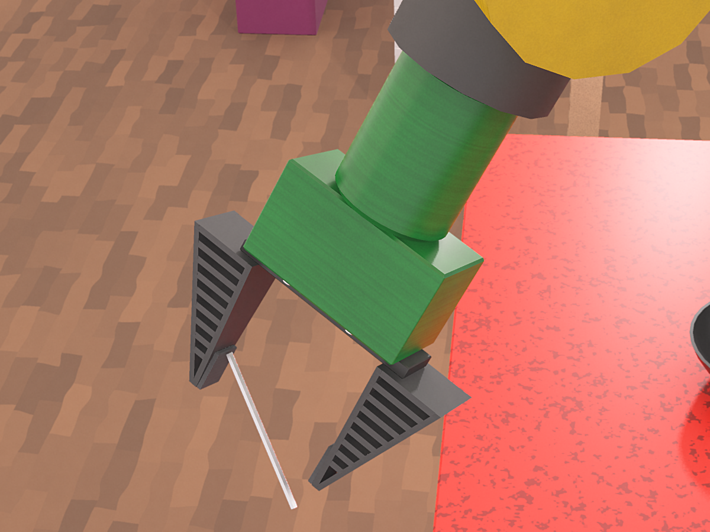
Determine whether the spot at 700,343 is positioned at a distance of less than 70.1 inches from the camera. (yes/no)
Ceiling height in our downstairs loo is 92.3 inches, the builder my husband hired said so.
yes
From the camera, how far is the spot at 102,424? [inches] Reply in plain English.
Its depth is about 96.2 inches.
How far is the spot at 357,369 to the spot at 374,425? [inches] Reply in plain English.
About 77.9 inches.
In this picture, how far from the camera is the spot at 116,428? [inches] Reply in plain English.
The camera is 95.8 inches from the spot at 116,428.
